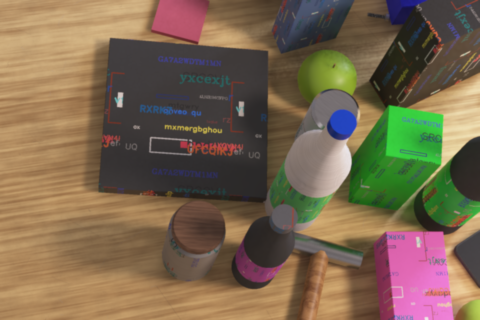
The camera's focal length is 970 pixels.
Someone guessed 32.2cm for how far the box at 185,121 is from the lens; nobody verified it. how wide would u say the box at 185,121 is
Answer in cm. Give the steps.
Depth ≈ 134.2 cm
Edges: (104, 115), (267, 126)
Size in pixels = √((267 - 104)² + (126 - 115)²) = 163 px
True size = depth × size in pixels / focal length = 134.2 × 163 / 970 = 22.6 cm
